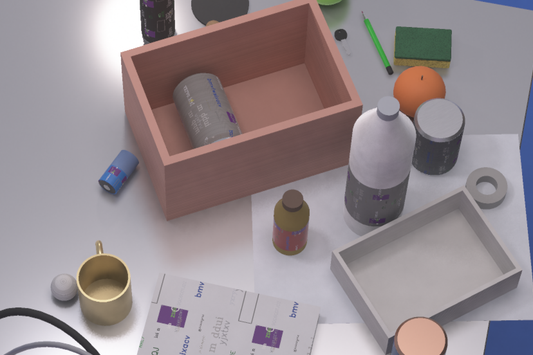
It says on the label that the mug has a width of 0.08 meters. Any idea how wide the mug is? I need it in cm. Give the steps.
Actual size ≈ 8.0 cm (given)
No estimate is needed, so the answer is 8.0 cm.
